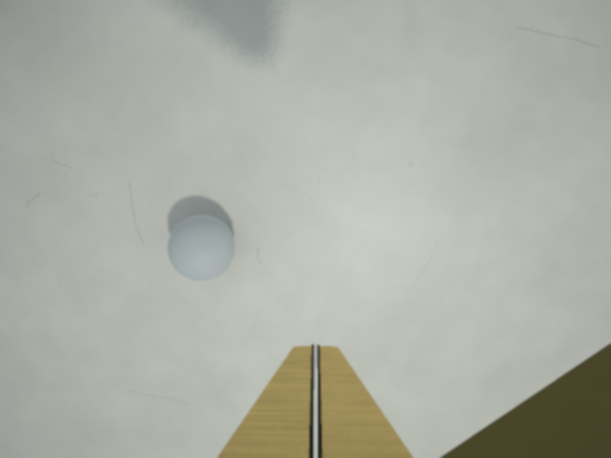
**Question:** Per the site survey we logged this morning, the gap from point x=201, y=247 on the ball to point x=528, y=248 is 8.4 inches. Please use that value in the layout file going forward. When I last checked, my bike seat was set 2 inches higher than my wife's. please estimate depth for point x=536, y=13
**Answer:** around 9.3 inches

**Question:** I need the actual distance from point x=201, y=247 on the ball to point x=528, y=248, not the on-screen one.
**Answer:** 8.4 inches

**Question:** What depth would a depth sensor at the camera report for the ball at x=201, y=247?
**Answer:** around 9.6 inches

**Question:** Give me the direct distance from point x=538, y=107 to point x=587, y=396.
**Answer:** around 43.8 inches

